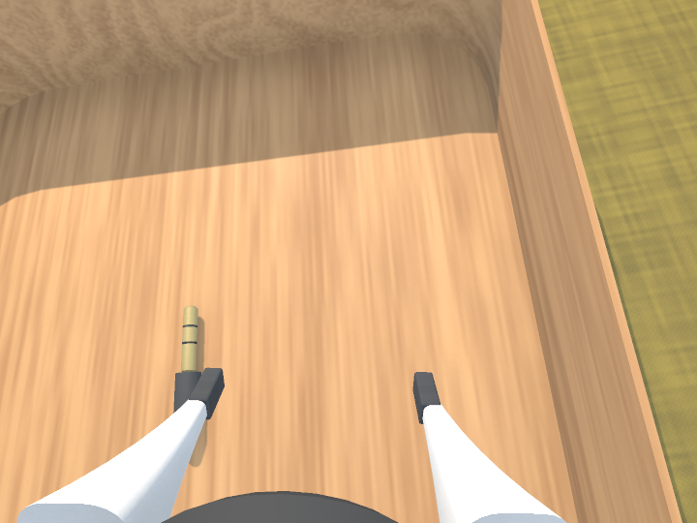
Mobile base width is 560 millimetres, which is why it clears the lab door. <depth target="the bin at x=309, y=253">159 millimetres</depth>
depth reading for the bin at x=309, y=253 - 159 millimetres.
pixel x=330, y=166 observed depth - 170 millimetres.
